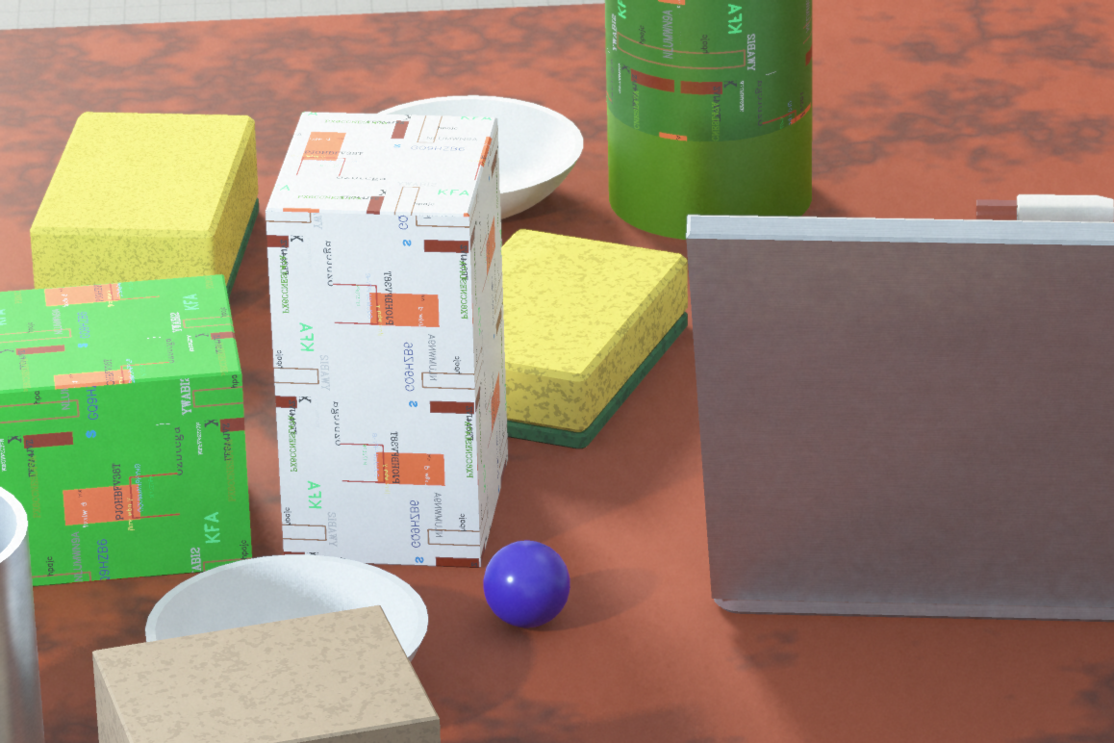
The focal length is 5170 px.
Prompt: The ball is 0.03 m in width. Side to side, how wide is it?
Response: 0.03 m

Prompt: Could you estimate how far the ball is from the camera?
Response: approximately 1.81 m

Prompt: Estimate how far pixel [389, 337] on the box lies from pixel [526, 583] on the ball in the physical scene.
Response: approximately 0.1 m

